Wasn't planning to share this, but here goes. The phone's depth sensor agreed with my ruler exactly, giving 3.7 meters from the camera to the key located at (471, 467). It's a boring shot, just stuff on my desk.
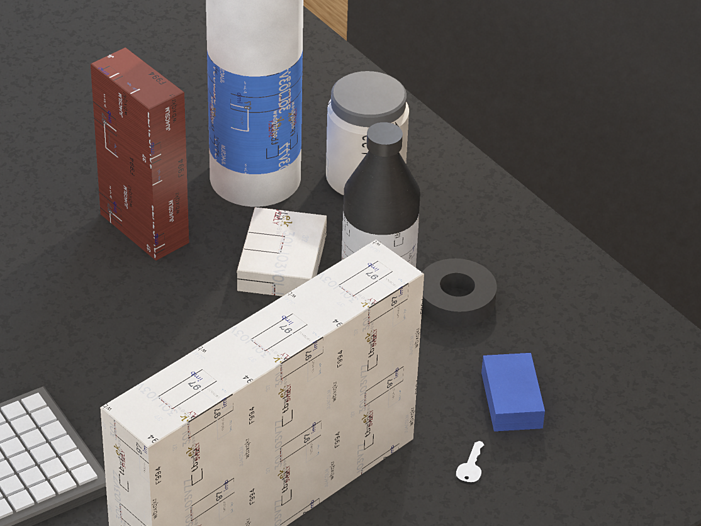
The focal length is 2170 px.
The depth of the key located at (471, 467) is 3.7 meters.
